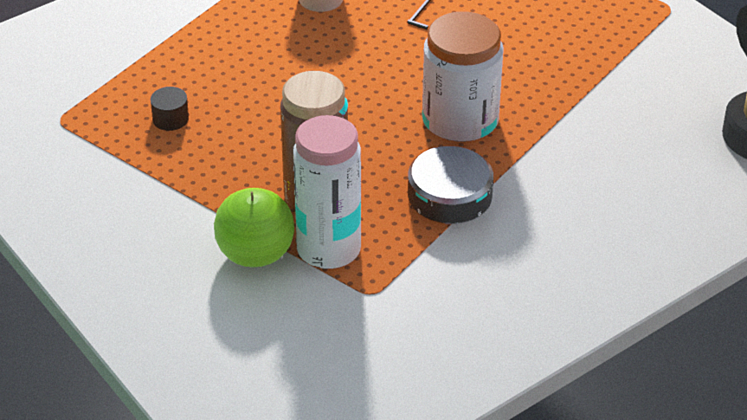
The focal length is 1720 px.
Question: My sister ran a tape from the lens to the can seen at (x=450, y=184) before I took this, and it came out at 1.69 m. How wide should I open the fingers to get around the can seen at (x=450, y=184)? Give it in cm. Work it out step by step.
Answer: Distance ~ 169.0 cm (from the question)
Opposite edges: (408, 185), (492, 185)
Size in pixels = 492 - 408 = 84 px
True size = distance * size in pixels / focal length = 169.0 * 84 / 1720 = 8.3 cm
